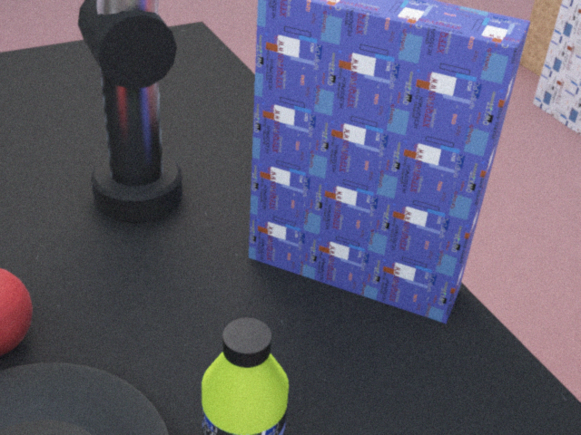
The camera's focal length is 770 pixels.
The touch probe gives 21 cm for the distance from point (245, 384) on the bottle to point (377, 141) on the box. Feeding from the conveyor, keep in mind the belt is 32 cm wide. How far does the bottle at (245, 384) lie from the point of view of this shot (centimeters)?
41 cm
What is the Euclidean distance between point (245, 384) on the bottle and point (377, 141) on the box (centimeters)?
21 cm
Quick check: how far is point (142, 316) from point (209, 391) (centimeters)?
18.8 cm
